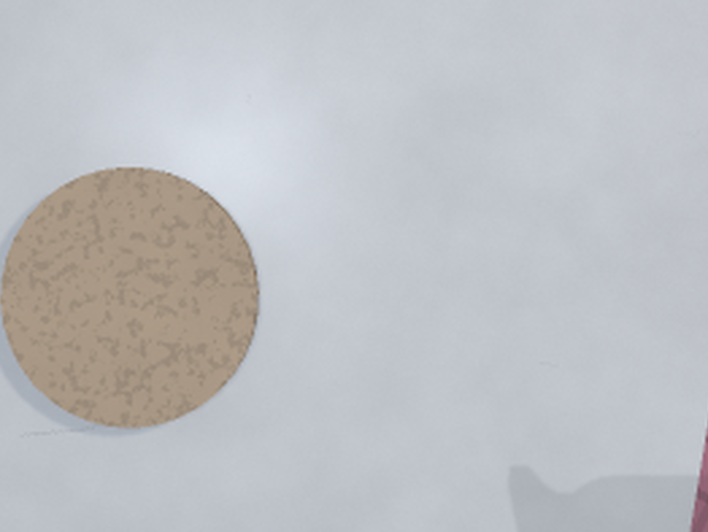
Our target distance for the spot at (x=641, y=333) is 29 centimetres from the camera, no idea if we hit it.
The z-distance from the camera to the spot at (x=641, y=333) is 38.2 centimetres.
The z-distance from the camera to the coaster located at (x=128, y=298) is 39 centimetres.
